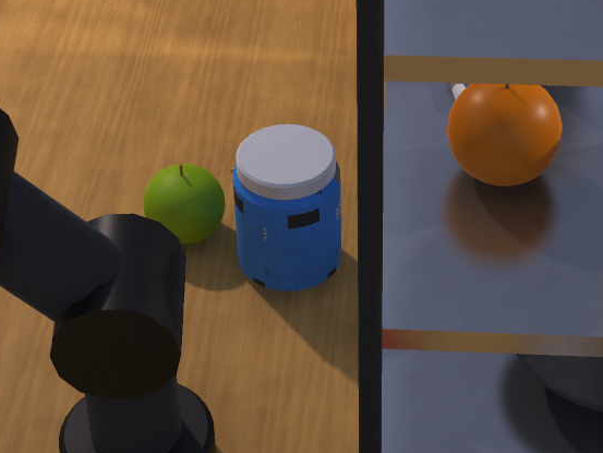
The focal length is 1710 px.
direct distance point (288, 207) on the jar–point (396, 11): 38 cm
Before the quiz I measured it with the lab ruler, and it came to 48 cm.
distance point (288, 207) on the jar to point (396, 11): 48 cm
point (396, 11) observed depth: 111 cm
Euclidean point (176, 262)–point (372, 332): 21 cm
